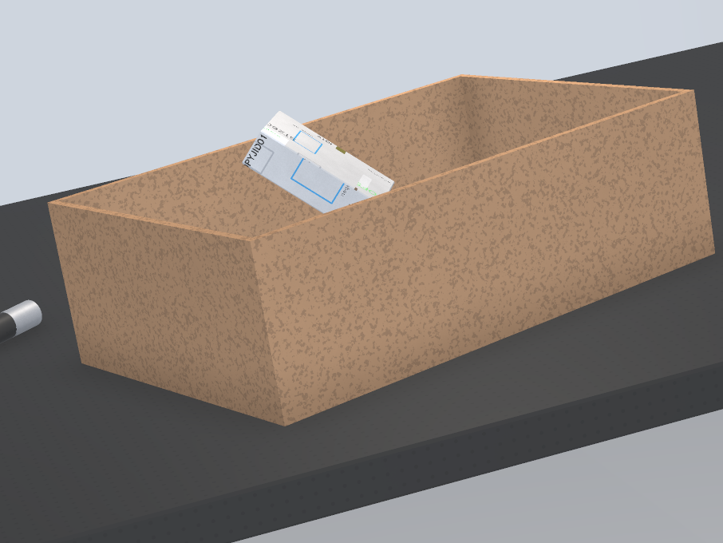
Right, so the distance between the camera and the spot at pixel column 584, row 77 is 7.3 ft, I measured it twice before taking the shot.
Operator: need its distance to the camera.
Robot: 7.3 ft.
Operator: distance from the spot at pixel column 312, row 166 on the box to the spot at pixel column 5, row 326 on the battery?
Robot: 1 ft.
